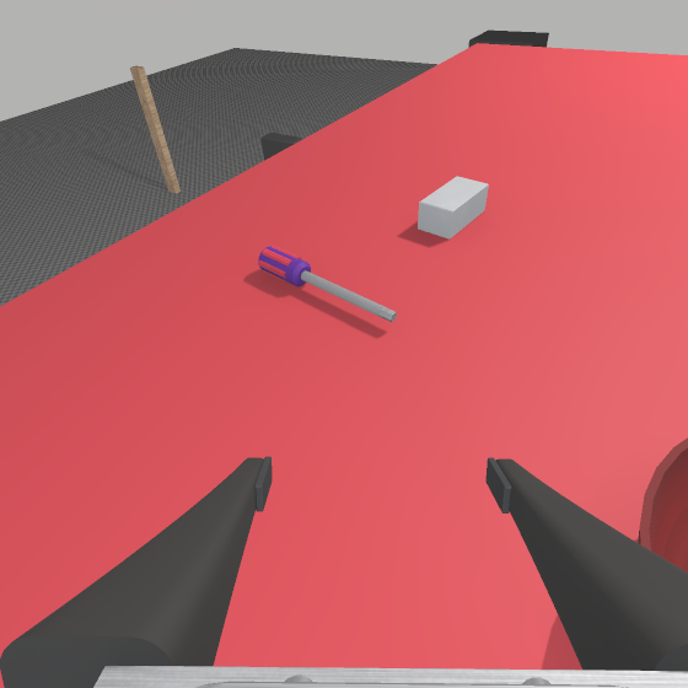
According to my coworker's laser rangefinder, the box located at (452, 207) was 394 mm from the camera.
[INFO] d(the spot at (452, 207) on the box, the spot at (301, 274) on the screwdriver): 140 mm
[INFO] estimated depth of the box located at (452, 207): 394 mm
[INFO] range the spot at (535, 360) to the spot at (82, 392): 280 mm
